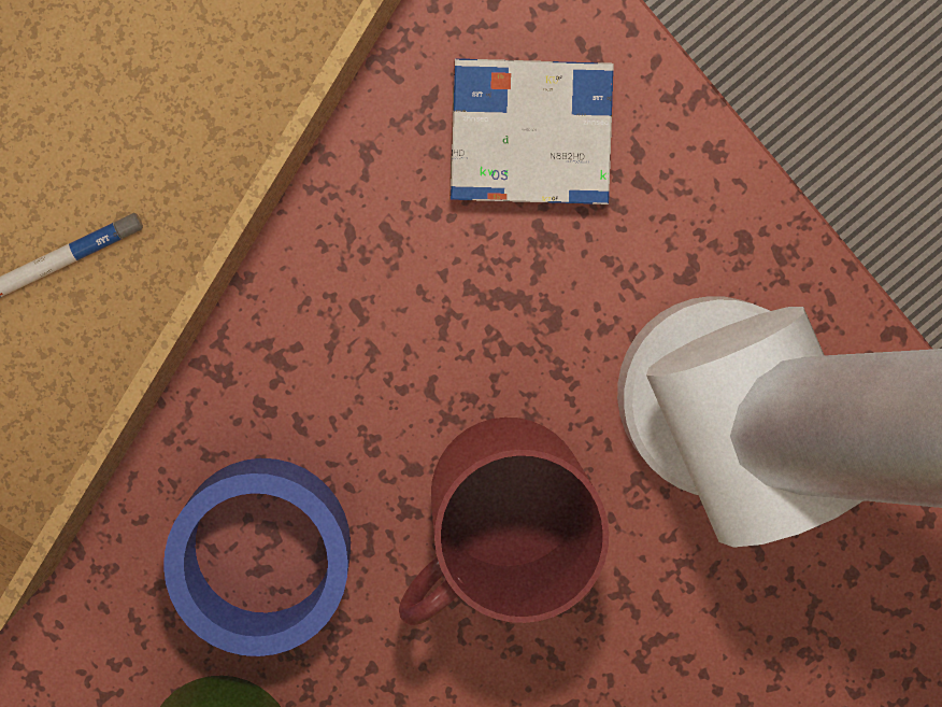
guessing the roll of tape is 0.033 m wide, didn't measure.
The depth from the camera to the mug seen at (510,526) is 0.905 m.
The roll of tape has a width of 0.096 m.
